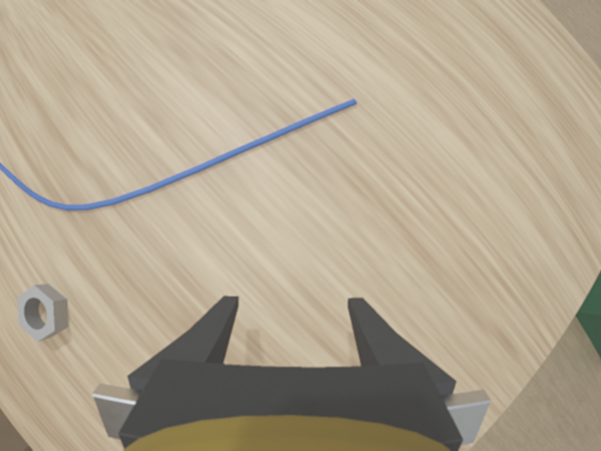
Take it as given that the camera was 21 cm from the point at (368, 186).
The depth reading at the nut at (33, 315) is 18.3 cm.
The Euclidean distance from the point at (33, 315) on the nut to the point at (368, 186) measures 23.5 cm.
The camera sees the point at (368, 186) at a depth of 21 cm.
